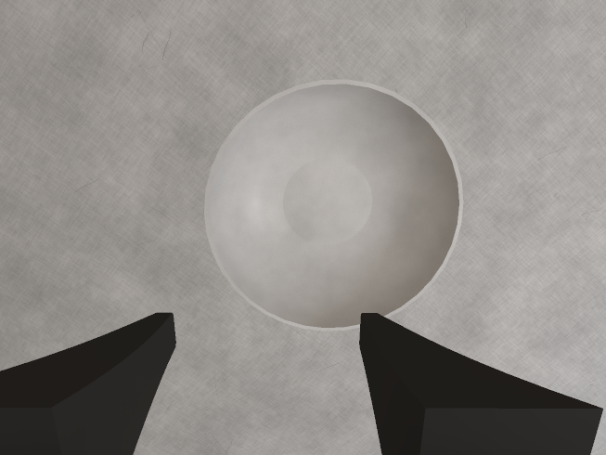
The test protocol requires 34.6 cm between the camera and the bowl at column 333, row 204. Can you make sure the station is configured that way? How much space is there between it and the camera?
approx. 32.2 cm

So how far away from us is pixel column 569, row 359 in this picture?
approx. 38 cm

